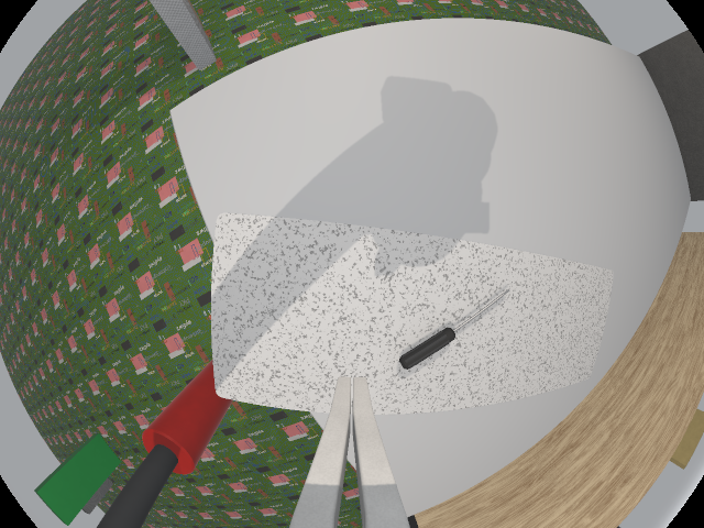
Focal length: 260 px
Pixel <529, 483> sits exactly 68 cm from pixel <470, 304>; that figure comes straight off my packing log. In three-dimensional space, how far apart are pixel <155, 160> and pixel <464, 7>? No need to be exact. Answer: 274 cm
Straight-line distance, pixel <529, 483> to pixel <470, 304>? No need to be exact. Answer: 68 cm
